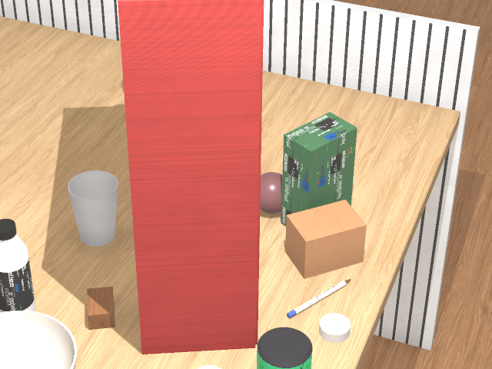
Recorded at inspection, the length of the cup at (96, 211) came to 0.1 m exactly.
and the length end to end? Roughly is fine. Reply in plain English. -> Along its longest axis, the cup at (96, 211) measures 0.1 m.
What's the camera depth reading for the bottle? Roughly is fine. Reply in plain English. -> Seen from the camera, the bottle lies at a depth of 1.2 m.
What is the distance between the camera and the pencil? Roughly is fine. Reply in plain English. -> The distance between the lens and the pencil is 1.3 m.
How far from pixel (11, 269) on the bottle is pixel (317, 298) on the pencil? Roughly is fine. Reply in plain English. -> A string stretched from pixel (317, 298) on the pencil to pixel (11, 269) on the bottle would measure 0.4 m.
